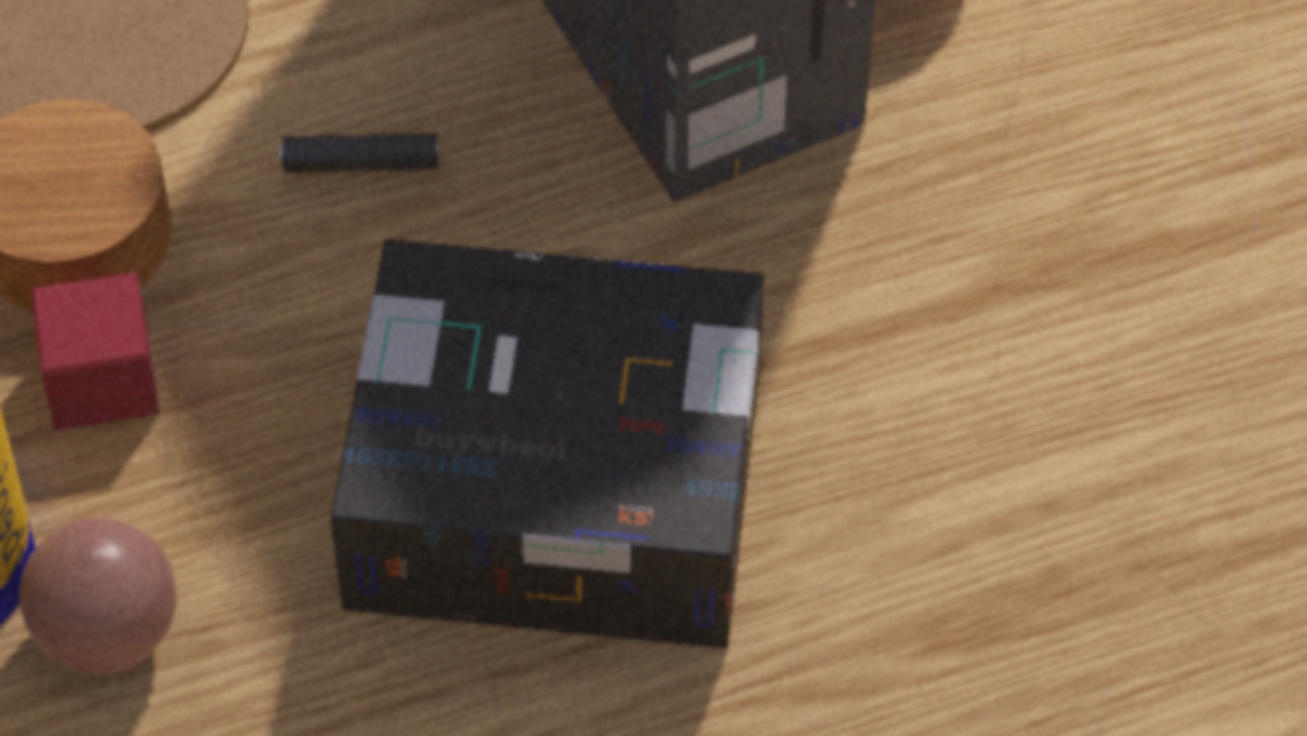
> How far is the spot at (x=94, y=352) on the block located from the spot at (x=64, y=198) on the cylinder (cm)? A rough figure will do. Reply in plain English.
6cm
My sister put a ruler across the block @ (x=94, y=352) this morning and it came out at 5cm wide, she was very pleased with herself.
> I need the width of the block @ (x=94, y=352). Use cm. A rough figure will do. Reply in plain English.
5cm
